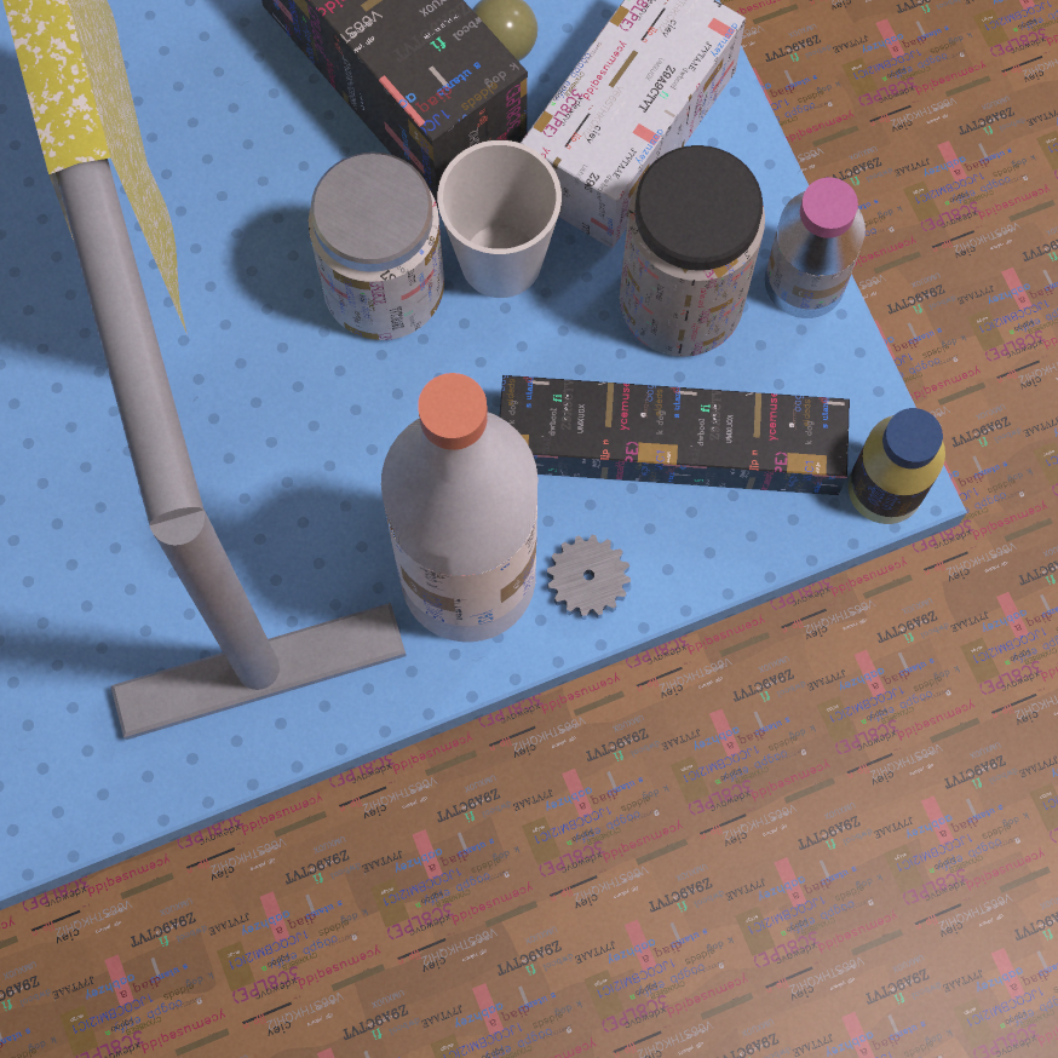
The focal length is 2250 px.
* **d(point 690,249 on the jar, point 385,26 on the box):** 0.23 meters
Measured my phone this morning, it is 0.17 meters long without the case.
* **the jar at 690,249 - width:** 0.07 meters
